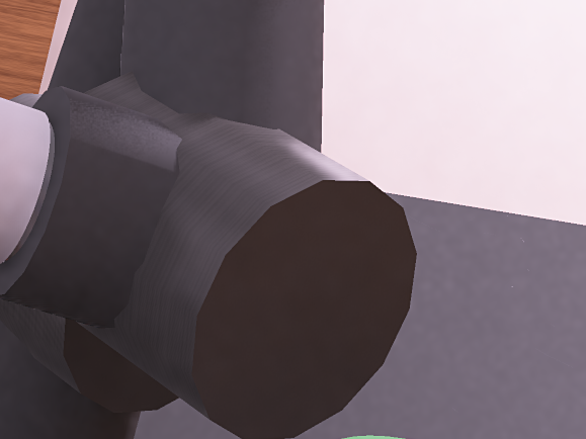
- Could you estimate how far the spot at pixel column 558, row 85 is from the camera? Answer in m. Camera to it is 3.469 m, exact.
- 3.469 m
